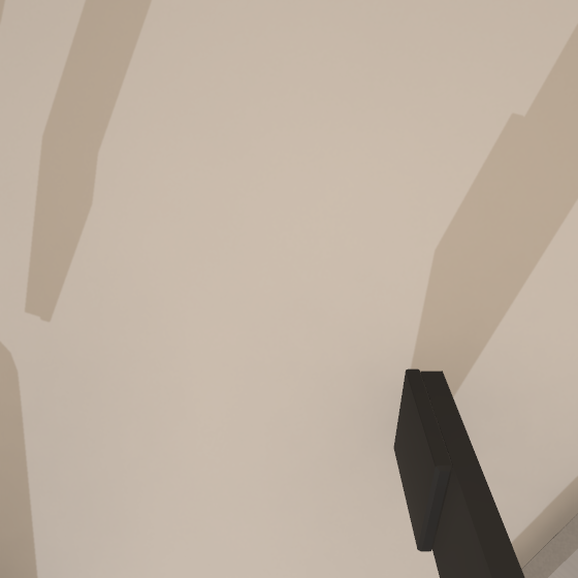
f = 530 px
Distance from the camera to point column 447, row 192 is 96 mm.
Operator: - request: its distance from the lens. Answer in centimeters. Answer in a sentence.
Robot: The z-distance from the camera to point column 447, row 192 is 9.6 cm.
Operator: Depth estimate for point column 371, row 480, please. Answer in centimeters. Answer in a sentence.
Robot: In camera coordinates, point column 371, row 480 has a depth of 10 cm.
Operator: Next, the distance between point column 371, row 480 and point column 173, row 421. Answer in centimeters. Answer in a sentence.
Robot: Going straight from point column 371, row 480 to point column 173, row 421 covers 4 cm.
